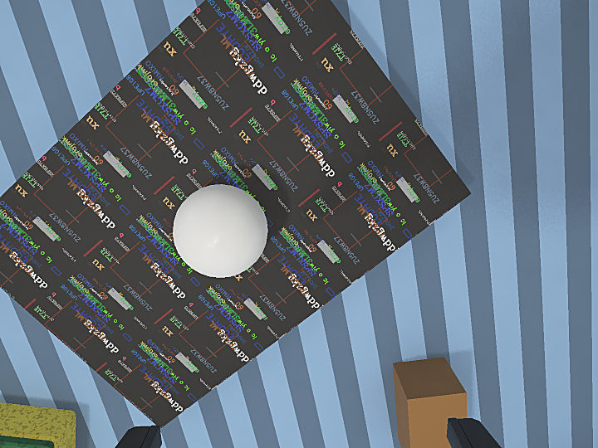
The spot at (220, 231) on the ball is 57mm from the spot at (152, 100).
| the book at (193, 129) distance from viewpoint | 149mm |
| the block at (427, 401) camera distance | 167mm |
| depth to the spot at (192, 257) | 130mm |
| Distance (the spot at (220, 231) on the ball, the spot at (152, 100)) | 57mm |
